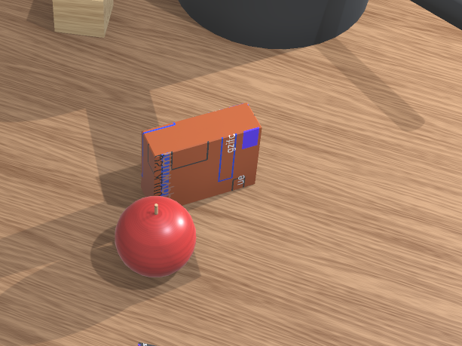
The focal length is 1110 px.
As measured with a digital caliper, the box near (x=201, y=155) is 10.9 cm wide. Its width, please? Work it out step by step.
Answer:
Actual size: about 10.9 cm (your figure)
No estimate is needed, so the answer is 10.9 cm.
